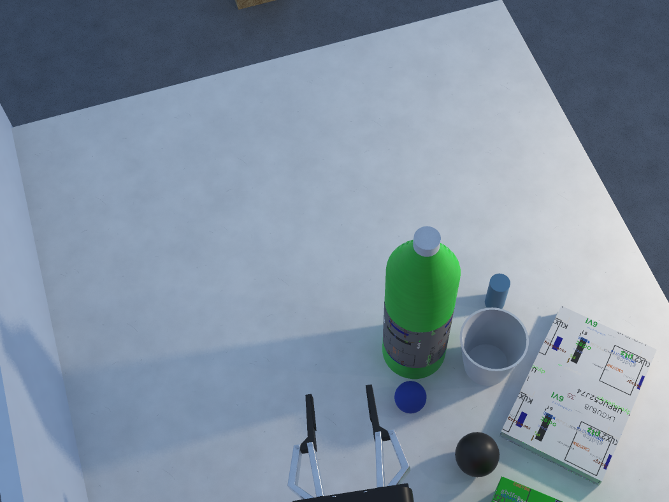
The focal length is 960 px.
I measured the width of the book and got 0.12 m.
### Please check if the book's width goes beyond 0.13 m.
No

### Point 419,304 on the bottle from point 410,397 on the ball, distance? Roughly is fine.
Around 0.17 m

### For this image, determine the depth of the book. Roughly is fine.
Around 1.1 m

